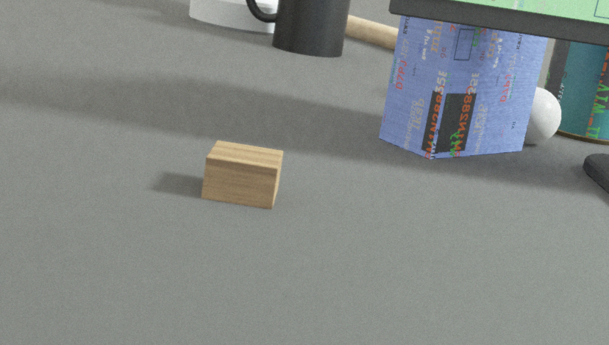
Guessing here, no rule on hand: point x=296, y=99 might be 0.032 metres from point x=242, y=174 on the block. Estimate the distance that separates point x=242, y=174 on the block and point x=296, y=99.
Straight line: 0.25 metres.
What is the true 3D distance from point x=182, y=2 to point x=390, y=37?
roughly 0.321 metres
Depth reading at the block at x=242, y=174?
Estimated at 0.362 metres.
